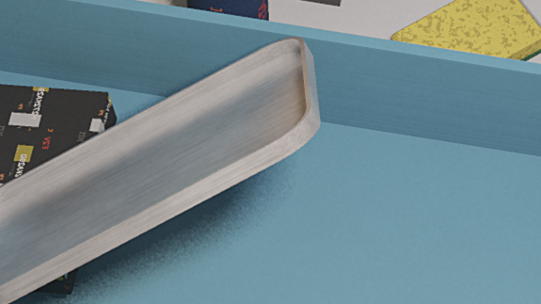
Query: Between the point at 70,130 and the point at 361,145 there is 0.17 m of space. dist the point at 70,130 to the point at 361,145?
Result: 0.17 m.
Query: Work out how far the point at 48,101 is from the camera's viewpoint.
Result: ~3.13 m.
